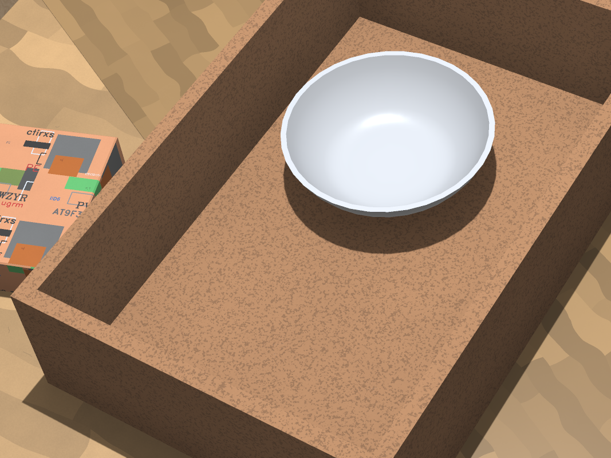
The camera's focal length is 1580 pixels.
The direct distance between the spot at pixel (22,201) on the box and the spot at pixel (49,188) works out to 1.6 cm.
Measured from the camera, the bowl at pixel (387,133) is 86.2 cm away.
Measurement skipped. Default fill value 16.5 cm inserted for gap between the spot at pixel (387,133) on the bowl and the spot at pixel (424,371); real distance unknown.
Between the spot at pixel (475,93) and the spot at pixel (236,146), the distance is 13.2 cm.
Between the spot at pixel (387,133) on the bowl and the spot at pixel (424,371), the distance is 15.4 cm.
